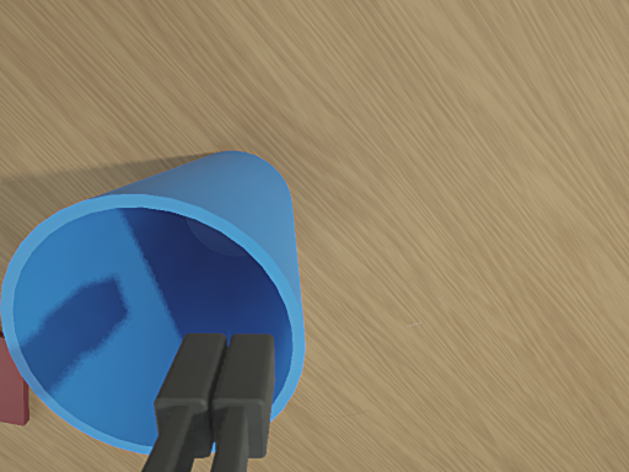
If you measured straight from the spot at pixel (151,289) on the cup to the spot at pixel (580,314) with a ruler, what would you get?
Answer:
19.9 centimeters
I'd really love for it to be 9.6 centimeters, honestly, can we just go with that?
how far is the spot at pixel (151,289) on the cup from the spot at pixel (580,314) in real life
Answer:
19.9 centimeters
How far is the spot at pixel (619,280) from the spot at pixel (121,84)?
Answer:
24.3 centimeters
